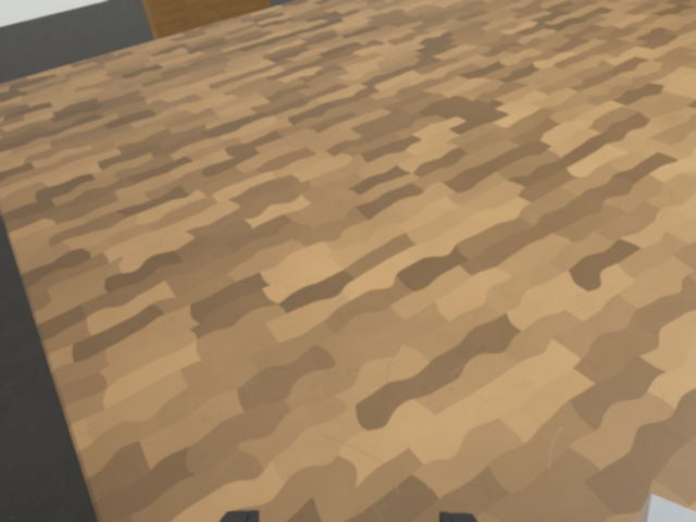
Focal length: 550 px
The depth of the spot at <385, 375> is 28 cm.
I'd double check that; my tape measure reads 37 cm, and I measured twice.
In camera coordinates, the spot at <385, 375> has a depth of 37 cm.
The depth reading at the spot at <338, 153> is 60 cm.
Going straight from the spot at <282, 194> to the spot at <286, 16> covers 58 cm.
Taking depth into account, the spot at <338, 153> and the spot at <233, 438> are 35 cm apart.
